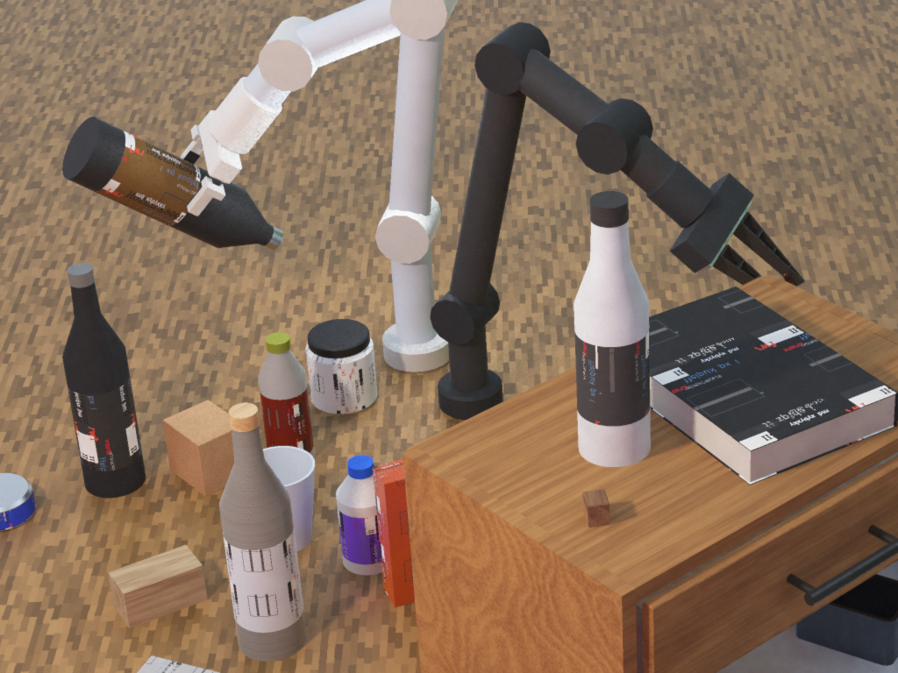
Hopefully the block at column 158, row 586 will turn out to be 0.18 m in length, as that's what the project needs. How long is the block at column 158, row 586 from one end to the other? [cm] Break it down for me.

Distance: about 236.2 cm
Edges: (113, 602), (202, 570)
Size in pixels = sqrt((202 - 113)^2 + (602 - 570)^2) = 95 px
Focal length: about 2090 px
Actual size = distance * size in pixels / focal length = 236.2 * 95 / 2090 = 10.7 cm
